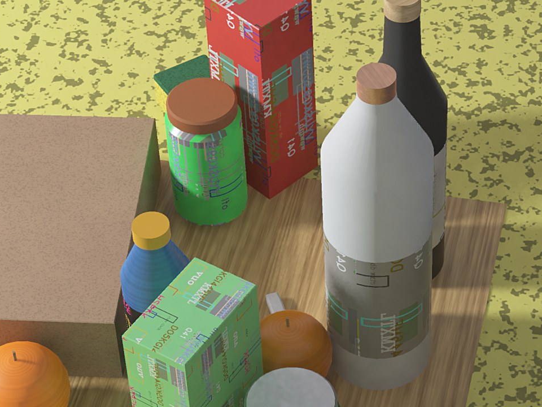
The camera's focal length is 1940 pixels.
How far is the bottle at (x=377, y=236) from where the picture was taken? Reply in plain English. The bottle at (x=377, y=236) sits 1.5 meters from the camera.
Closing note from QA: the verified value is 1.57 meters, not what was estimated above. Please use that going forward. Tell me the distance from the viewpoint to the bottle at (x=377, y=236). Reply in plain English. The bottle at (x=377, y=236) sits 1.57 meters from the camera.
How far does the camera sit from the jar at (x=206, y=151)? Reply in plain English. Measured from the camera, the jar at (x=206, y=151) is 1.78 meters away.
